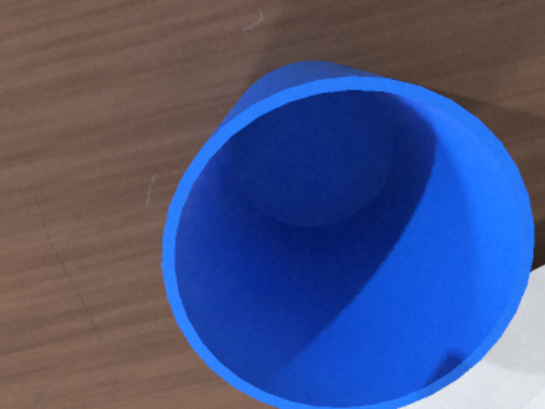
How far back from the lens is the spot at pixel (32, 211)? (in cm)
The z-distance from the camera to the spot at pixel (32, 211) is 27.9 centimetres.
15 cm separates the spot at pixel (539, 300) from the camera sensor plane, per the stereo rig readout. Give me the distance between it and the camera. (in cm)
Along the camera's viewing axis, the spot at pixel (539, 300) is 15 centimetres out.
